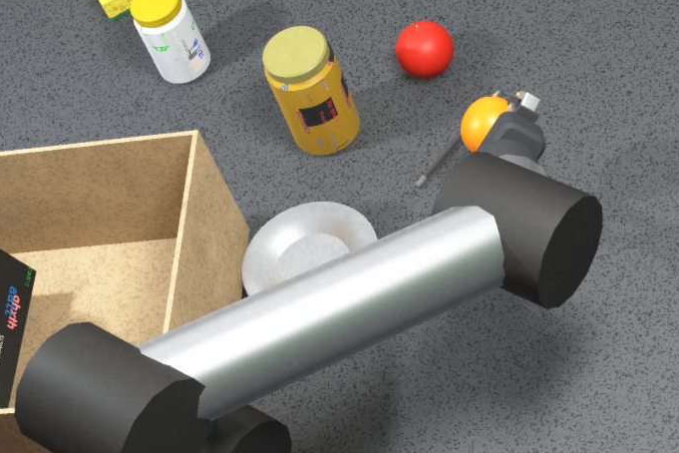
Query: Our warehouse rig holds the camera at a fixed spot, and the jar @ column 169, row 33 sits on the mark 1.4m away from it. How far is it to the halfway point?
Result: 0.7m
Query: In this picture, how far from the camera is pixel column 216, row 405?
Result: 1m
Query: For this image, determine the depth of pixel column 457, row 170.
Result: 1.1m
